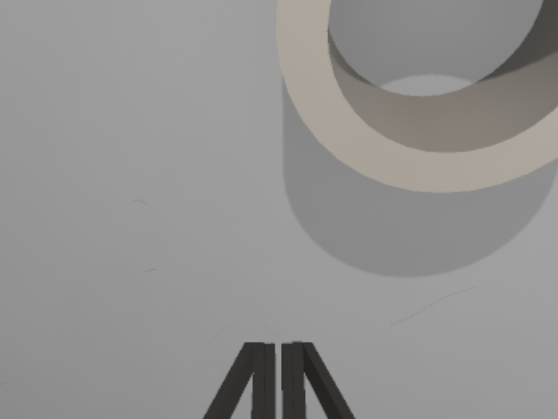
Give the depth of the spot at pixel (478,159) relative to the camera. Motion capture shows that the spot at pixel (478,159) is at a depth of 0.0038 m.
It looks closer to 0.184 m, so I'd double-check that 0.0038 m.
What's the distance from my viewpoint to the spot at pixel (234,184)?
0.248 m
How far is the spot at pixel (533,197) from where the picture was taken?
0.245 m
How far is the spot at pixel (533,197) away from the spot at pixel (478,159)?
0.076 m
